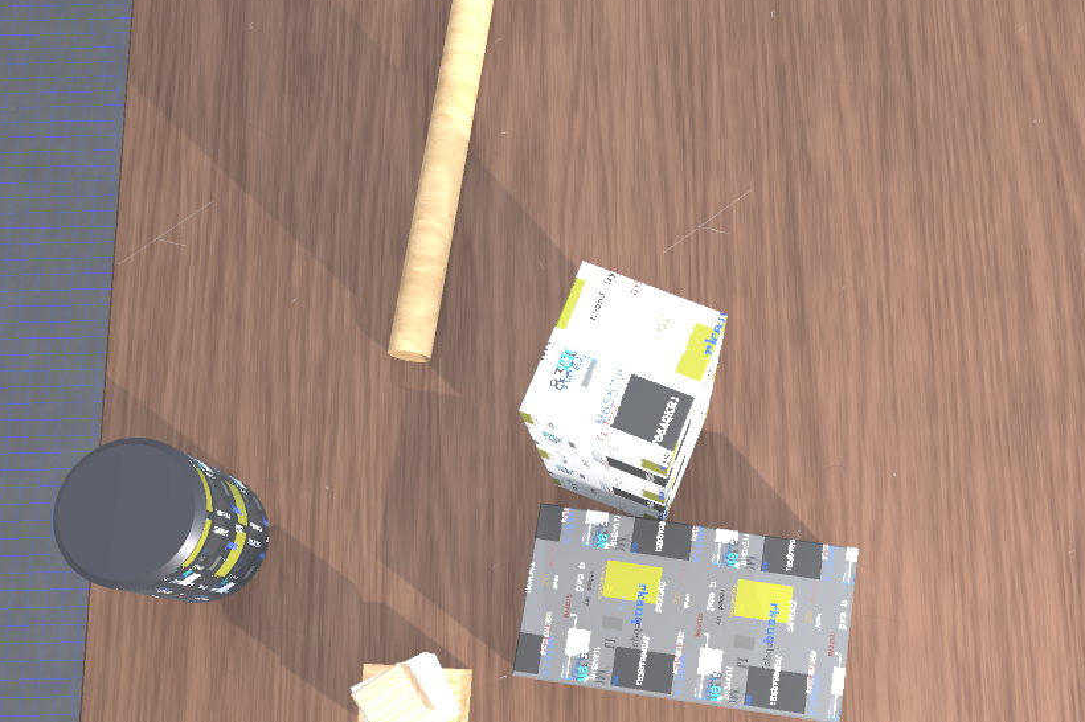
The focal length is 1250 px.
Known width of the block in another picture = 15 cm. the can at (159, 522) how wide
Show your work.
Depth: about 60.2 cm
Edges: (144, 594), (179, 451)
Size in pixels = sqrt((179 - 144)^2 + (594 - 451)^2) = 147 px
Real size = depth * size in pixels / focal length = 60.2 * 147 / 1250 = 7.1 cm
